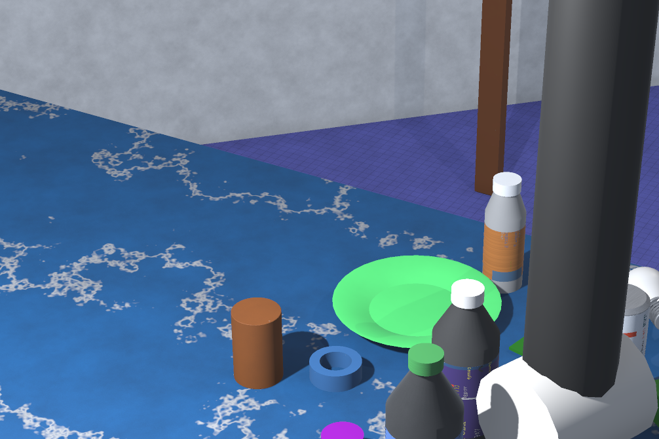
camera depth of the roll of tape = 1.65 m
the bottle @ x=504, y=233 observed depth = 1.77 m
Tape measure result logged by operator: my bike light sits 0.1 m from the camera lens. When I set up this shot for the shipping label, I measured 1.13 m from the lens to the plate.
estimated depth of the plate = 1.13 m
